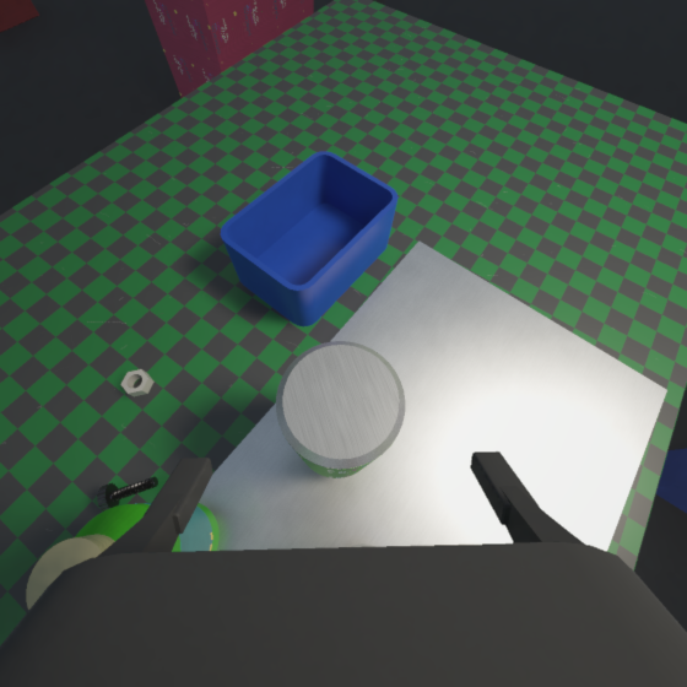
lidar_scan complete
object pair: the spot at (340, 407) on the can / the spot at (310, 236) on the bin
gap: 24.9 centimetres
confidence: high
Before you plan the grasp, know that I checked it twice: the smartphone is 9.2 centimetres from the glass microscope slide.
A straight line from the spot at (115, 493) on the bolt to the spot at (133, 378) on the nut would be 9.2 centimetres long.
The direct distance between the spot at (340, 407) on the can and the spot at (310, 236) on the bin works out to 24.9 centimetres.
